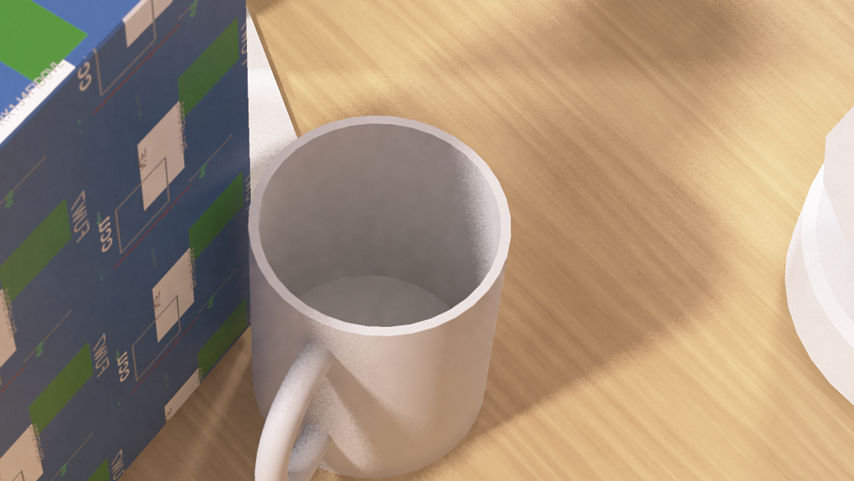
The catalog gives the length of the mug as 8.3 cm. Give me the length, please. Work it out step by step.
True size = 8.3 cm (as stated)
There's nothing to calculate: the length is 8.3 cm.
